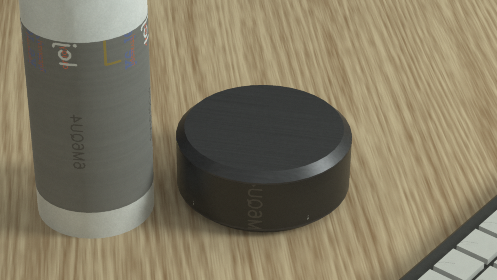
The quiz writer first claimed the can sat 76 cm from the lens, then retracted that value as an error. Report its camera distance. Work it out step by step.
Physical size ≈ 8.3 cm
Endpoints: (176, 158), (350, 158)
Apparent size = 350 - 176 = 174 px
Focal length ≈ 1340 px
Distance from the camera = focal length × physical size / apparent size = 1340 × 8.3 / 174 = 63.9 cm
